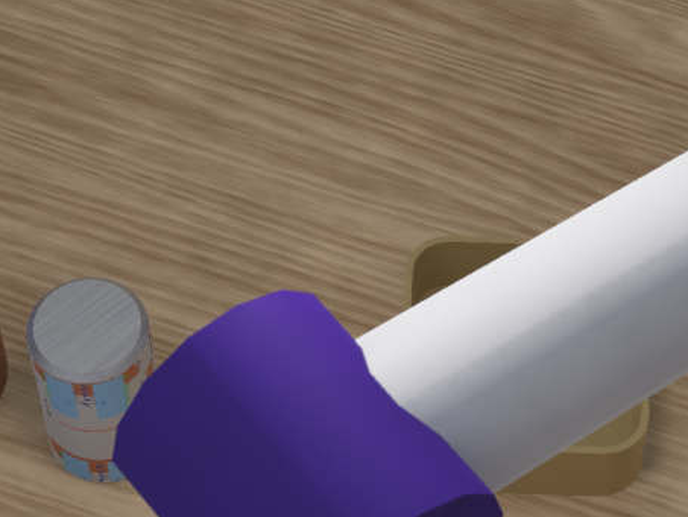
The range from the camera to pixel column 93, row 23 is 173.7 centimeters.
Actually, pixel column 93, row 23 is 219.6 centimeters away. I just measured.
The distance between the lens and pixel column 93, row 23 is 219.6 centimeters.
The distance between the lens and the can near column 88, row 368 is 185 centimeters.
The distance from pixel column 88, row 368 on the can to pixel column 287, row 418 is 82.4 centimeters.
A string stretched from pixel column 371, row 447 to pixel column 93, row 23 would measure 120.9 centimeters.
